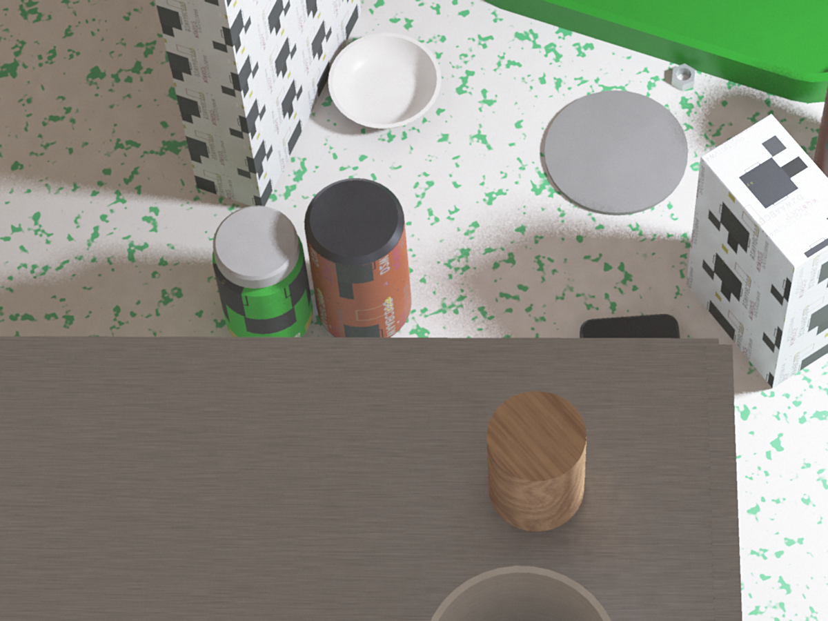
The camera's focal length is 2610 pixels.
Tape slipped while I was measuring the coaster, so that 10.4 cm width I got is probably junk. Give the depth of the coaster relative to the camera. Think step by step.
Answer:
Real size ≈ 10.1 cm
Edges: (544, 153), (687, 153)
Size in pixels = 687 - 544 = 143 px
Depth = focal length * real size / size in pixels = 2610 * 10.1 / 143 = 184.3 cm
